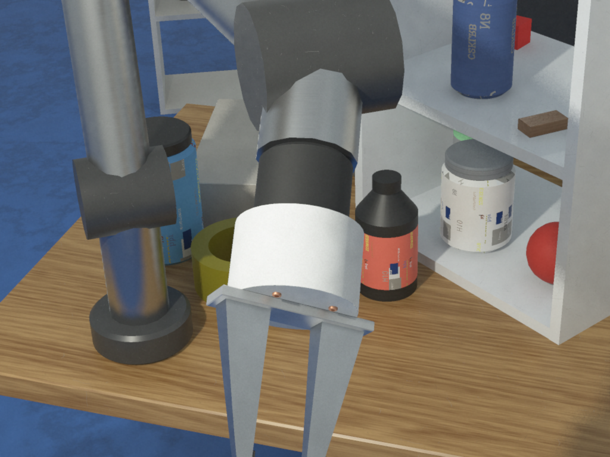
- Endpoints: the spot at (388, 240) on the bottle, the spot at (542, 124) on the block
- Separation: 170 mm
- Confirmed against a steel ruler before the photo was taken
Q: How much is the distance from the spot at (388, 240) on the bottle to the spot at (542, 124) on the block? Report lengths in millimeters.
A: 170 mm
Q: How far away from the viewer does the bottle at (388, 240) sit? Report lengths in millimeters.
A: 1039 mm
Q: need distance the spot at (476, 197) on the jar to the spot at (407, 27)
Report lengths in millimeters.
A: 176 mm
